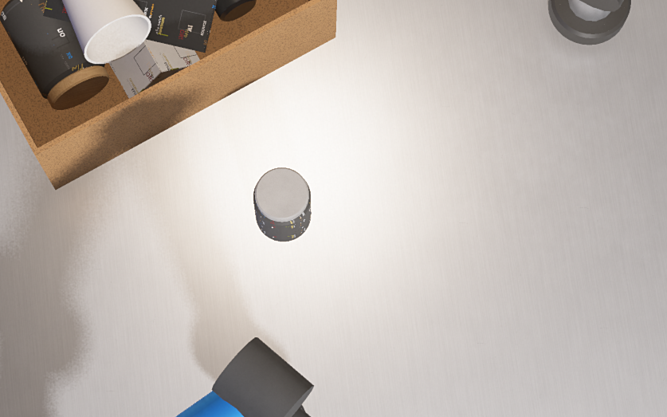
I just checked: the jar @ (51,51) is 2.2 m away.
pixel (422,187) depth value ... 2.3 m
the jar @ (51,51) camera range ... 2.2 m
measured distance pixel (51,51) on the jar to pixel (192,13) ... 0.2 m
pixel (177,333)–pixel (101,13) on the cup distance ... 0.4 m
